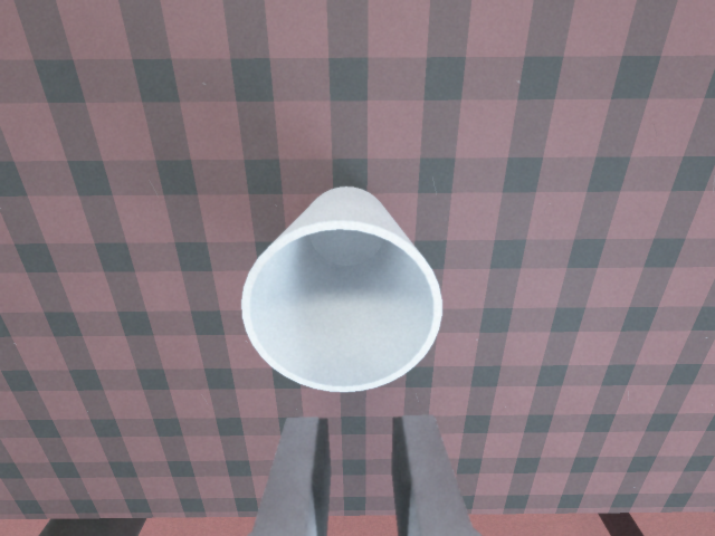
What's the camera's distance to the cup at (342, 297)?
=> About 22 centimeters
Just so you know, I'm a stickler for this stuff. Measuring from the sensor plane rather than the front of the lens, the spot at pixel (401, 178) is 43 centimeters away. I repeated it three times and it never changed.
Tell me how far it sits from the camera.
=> 43 centimeters
